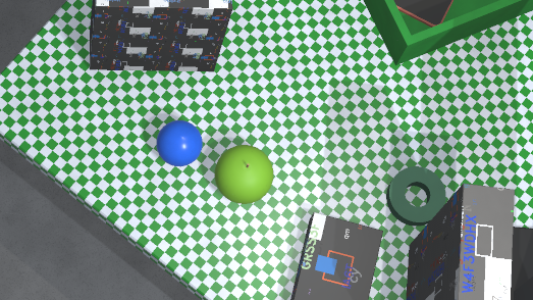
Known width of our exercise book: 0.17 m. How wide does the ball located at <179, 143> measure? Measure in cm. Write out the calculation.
Depth: about 209.1 cm
Edges: (156, 143), (202, 143)
Span in pixels = 202 - 156 = 46 px
Focal length: about 1720 px
True span = depth * span in pixels / focal length = 209.1 * 46 / 1720 = 5.6 cm
